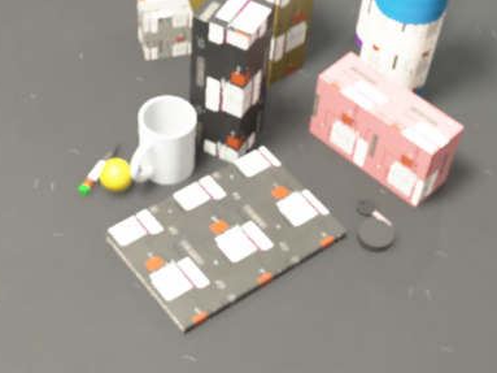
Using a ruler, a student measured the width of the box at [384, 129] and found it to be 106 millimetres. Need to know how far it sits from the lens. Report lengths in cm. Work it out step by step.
True size = 10.6 cm (given)
Edges: (357, 164), (407, 90)
Size in pixels = sqrt((407 - 357)**2 + (164 - 90)**2) = 89 px
Focal length ~ 1000 px
Distance = focal length * true size / size in pixels = 1000 * 10.6 / 89 = 119.1 cm
